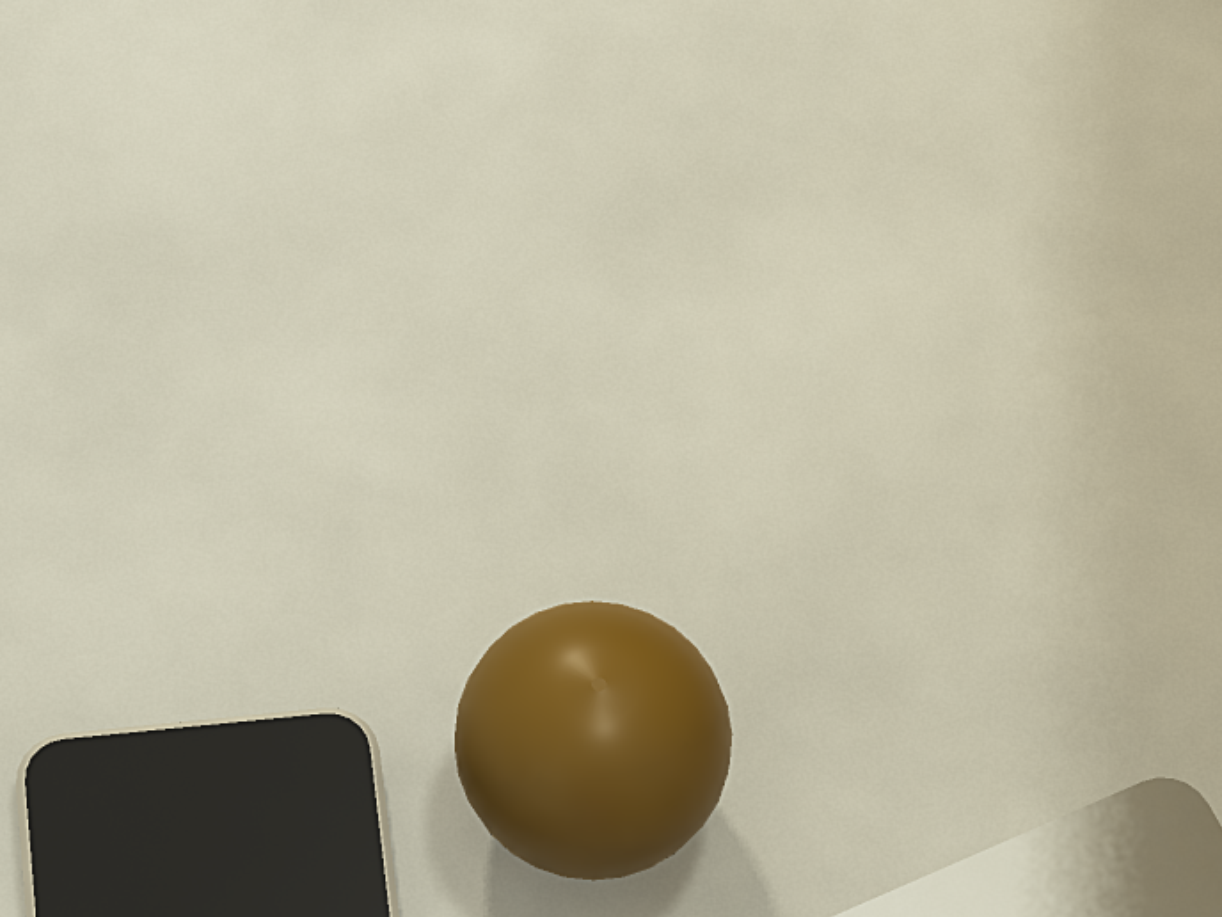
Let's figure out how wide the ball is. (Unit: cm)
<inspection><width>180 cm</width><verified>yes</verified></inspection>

180 cm can't be right. It looks like about 6 cm.

